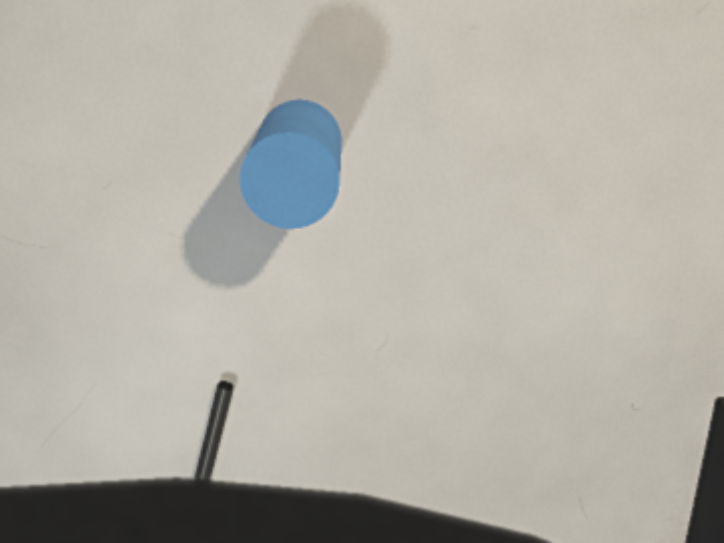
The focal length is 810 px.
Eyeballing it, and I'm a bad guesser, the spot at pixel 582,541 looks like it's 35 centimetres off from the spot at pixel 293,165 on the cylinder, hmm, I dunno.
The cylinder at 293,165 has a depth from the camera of 18.3 centimetres.
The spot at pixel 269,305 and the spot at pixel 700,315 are 12.8 centimetres apart.
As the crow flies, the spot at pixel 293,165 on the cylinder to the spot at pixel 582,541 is 17.3 centimetres.
